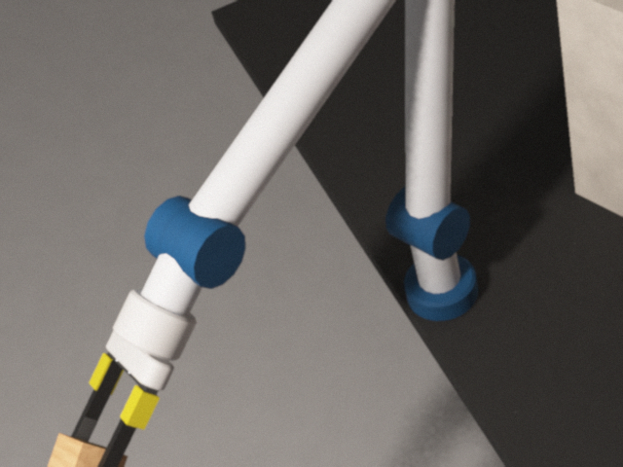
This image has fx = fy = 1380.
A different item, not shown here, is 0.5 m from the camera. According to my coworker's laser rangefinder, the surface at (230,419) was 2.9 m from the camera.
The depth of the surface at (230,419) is 2.9 m.
